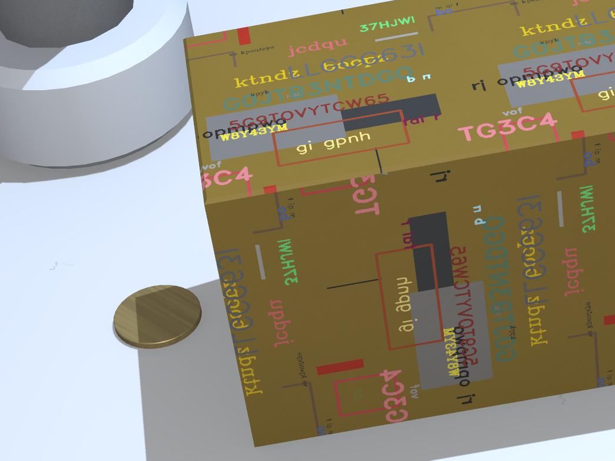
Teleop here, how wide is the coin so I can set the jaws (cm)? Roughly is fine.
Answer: 2 cm
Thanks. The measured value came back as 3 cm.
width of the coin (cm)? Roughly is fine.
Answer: 3 cm
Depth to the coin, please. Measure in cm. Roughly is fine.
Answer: 71 cm
